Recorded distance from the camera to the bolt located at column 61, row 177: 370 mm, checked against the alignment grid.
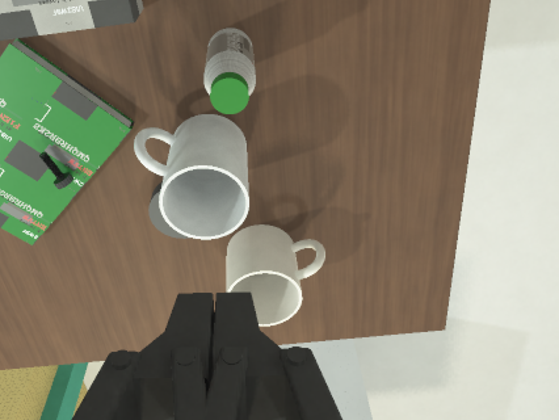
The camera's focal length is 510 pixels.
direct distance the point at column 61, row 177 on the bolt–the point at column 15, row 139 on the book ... 42 mm
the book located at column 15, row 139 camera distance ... 359 mm
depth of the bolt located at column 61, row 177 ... 370 mm
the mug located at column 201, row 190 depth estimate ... 389 mm
